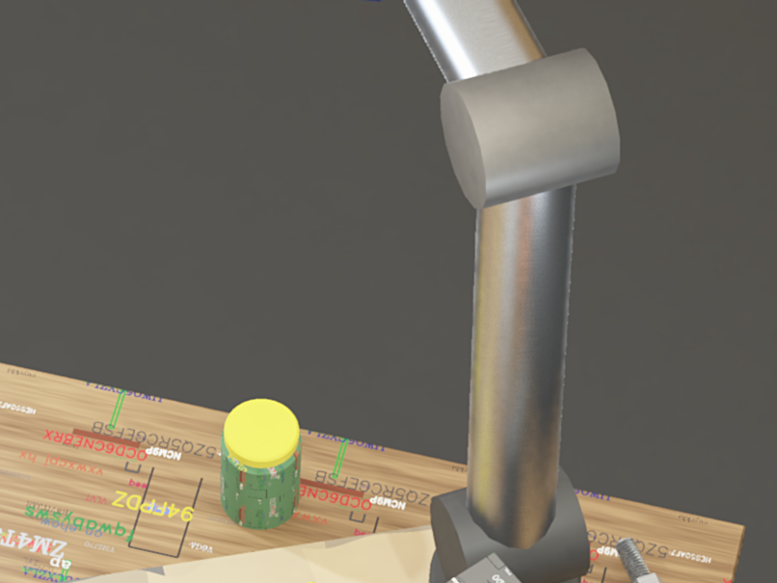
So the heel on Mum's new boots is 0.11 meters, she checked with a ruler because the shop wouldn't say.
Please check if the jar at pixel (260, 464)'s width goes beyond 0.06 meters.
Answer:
yep
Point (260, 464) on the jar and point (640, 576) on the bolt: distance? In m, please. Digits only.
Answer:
0.37
